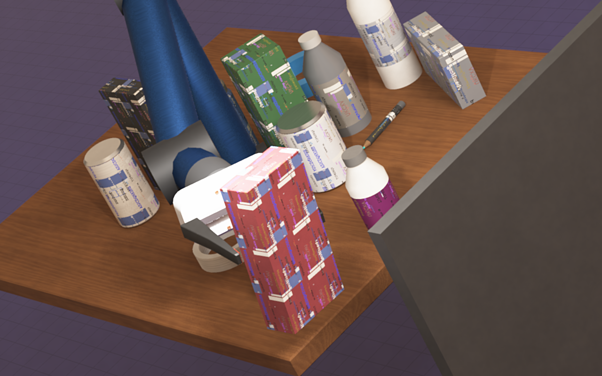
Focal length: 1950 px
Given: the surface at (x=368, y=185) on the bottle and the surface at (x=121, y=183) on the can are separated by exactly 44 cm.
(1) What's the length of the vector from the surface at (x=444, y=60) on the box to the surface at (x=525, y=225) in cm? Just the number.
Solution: 51
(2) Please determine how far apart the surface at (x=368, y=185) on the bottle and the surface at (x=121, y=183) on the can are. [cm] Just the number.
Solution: 44
